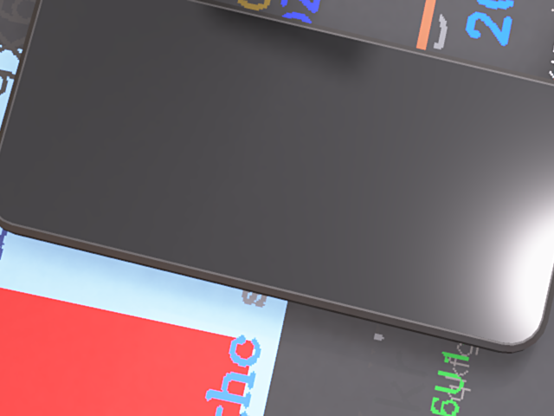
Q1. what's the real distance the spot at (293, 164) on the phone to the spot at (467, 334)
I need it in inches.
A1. About 2.3 inches

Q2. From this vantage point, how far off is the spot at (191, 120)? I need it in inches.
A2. About 15.7 inches

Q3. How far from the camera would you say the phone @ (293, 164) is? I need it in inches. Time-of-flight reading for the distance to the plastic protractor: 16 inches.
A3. About 15.6 inches

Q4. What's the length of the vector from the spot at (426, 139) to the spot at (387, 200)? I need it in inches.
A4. About 0.7 inches

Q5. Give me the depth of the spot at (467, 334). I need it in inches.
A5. About 15.3 inches

